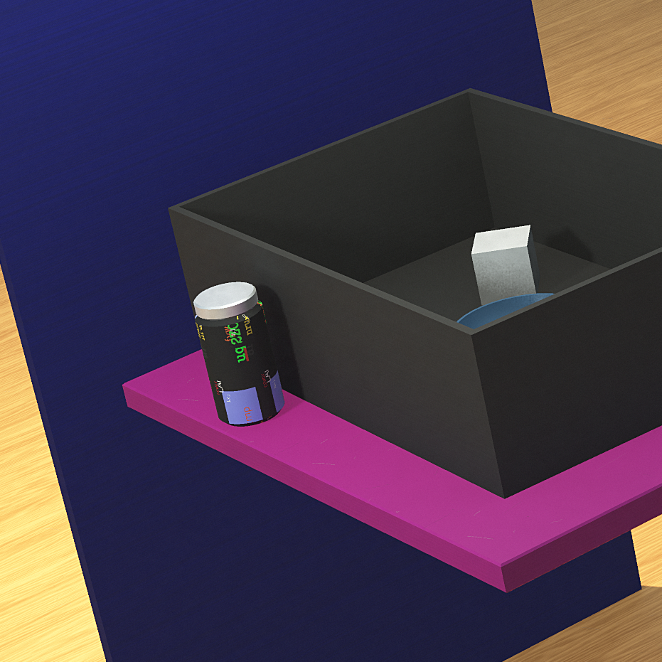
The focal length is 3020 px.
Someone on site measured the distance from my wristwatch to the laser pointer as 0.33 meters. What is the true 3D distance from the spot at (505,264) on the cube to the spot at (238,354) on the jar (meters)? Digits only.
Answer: 0.35
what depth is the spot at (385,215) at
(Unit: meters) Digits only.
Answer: 3.4
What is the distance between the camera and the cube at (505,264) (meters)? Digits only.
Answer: 3.25
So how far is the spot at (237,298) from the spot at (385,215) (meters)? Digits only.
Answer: 0.38
